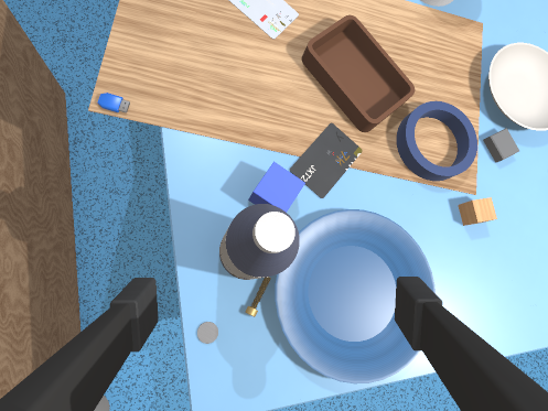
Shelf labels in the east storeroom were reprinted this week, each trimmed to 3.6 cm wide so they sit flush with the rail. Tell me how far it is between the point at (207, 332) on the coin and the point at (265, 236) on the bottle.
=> about 18.5 cm
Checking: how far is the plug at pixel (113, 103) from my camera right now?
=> about 44.8 cm
